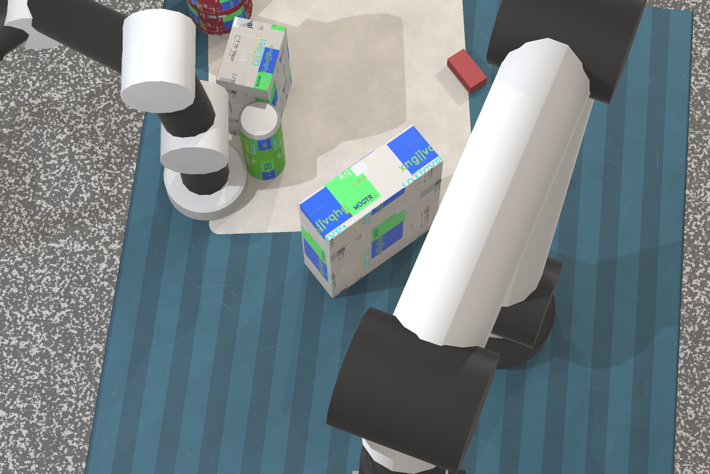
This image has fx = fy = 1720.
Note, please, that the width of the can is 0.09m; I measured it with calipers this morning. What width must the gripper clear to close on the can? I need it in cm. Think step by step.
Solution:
Real span ≈ 9.0 cm (given)
There's nothing to calculate: the width is 9.0 cm.
